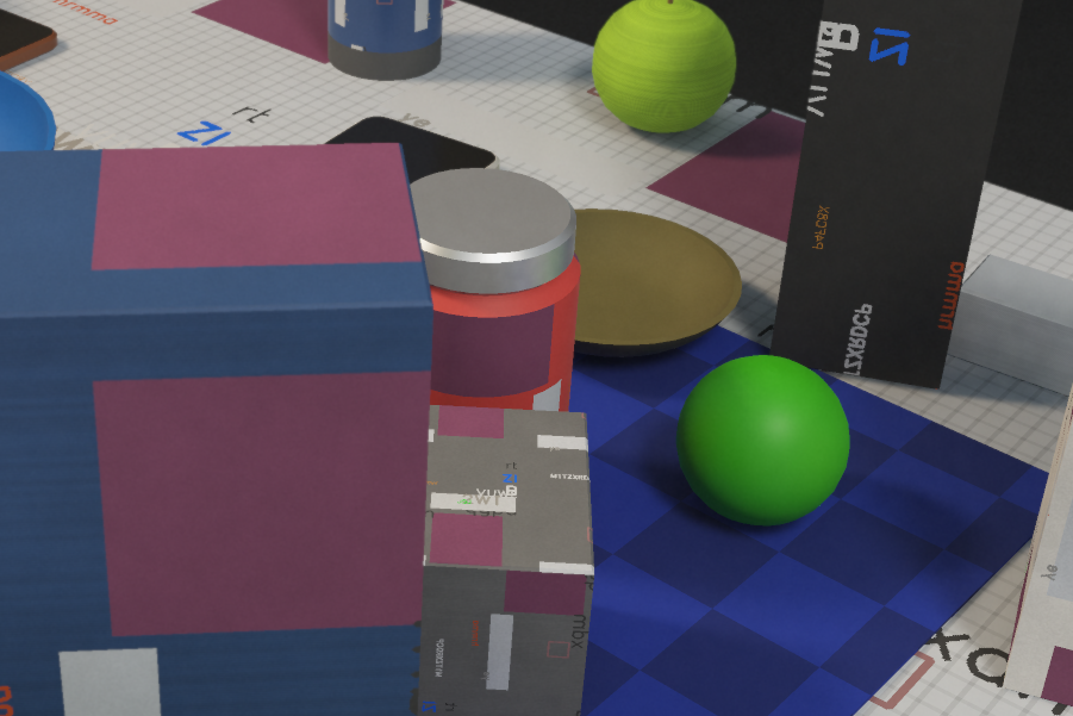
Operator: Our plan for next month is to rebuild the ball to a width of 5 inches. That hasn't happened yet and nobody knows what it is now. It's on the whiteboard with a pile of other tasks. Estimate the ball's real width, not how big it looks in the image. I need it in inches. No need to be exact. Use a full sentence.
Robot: The ball has a width of 2 inches.
